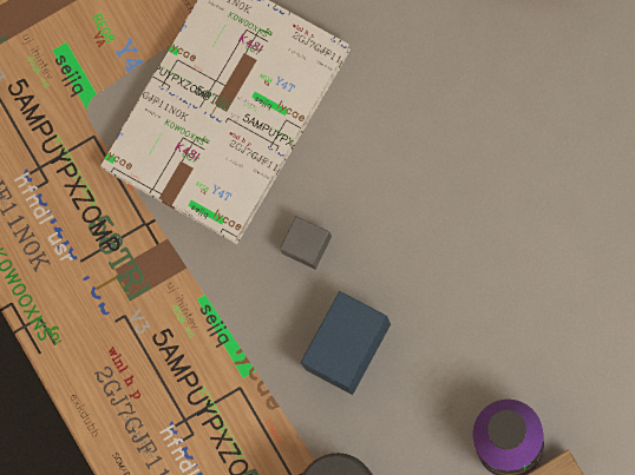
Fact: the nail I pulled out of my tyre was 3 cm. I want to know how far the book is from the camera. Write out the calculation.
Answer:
Physical span ~ 19.1 cm
Edges: (168, 205), (282, 9)
Apparent span = sqrt((282 - 168)**2 + (205 - 9)**2) = 227 px
Focal length ~ 3180 px
Depth = focal length * physical span / apparent span = 3180 * 19.1 / 227 = 267.6 cm
